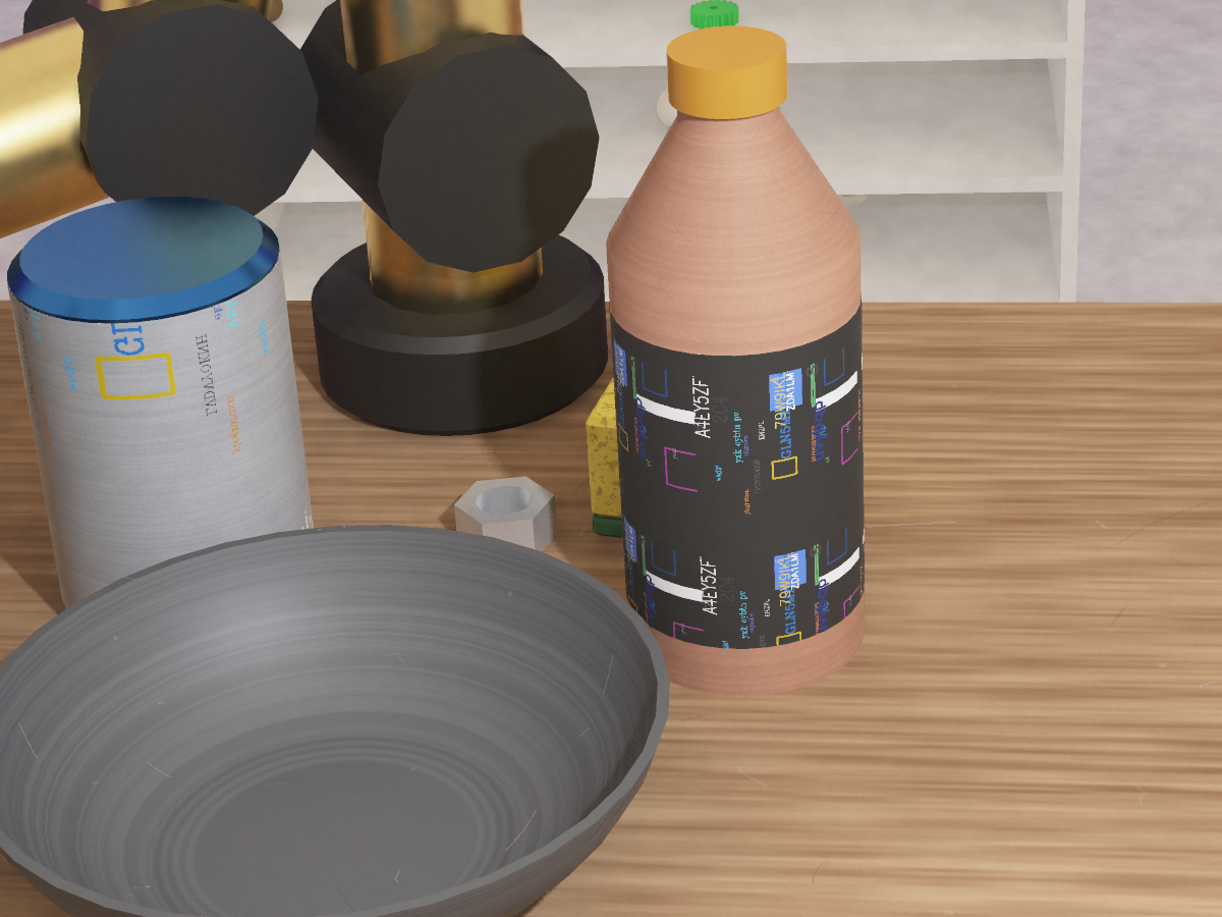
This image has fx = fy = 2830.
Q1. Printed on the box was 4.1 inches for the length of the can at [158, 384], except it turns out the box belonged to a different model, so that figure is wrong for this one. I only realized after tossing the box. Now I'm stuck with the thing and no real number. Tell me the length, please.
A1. 4 inches

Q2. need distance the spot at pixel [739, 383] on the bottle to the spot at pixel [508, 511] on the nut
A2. 5.8 inches

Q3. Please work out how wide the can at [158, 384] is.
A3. 2.8 inches

